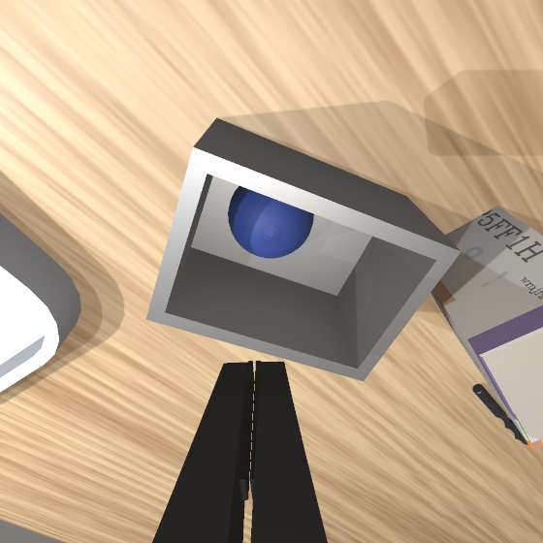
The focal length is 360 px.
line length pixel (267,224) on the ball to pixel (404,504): 34.3 cm
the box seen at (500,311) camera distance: 14.4 cm
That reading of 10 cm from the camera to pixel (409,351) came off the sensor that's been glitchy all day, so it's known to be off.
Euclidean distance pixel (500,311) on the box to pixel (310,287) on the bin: 9.7 cm
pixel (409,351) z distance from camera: 24.4 cm
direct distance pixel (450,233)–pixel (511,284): 5.3 cm
